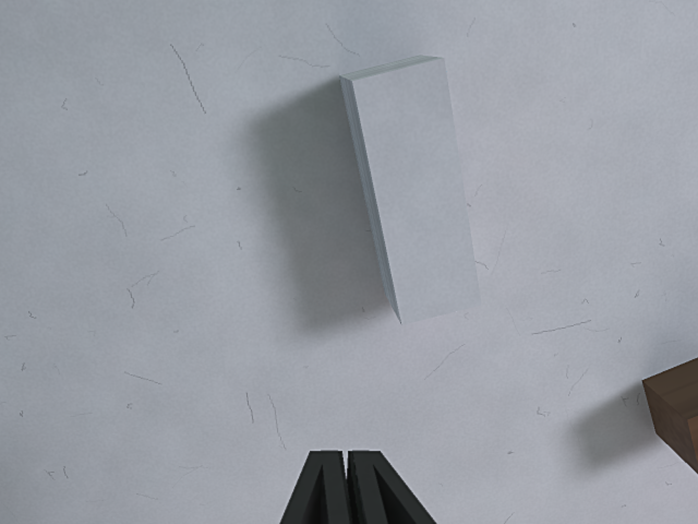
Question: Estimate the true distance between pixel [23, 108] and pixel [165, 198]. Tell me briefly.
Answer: Around 35 mm.

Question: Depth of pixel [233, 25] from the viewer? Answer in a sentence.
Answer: Its depth is about 133 mm.

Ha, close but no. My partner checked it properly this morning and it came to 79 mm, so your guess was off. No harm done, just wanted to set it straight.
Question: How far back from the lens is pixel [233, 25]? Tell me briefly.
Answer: From what you told me, 79 mm.

